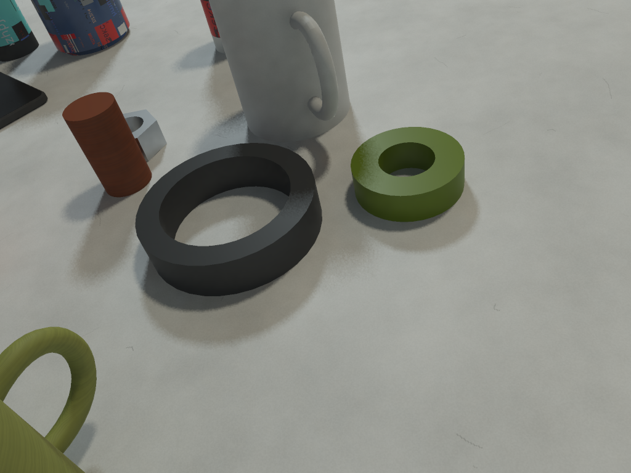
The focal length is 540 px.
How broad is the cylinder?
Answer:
about 1.3 inches
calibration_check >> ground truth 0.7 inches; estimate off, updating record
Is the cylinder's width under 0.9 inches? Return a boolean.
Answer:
true
